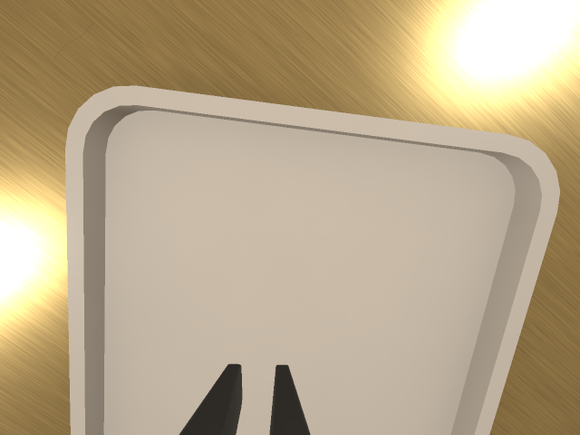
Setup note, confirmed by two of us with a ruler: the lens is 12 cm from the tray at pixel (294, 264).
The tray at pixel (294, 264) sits 12 cm from the camera.
